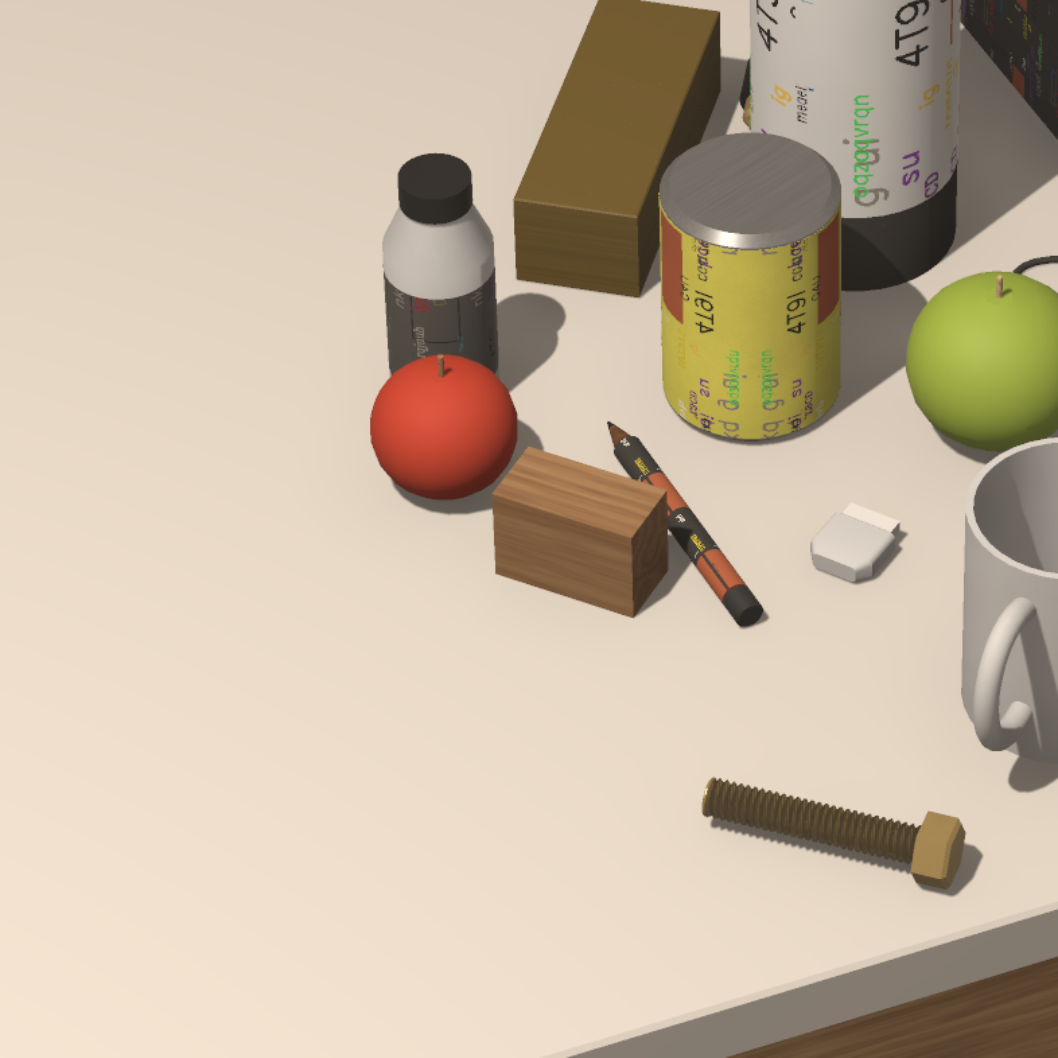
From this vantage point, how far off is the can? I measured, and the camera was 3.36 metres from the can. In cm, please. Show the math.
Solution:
Depth ≈ 336.0 cm (as stated)
Answer: 336.0 cm
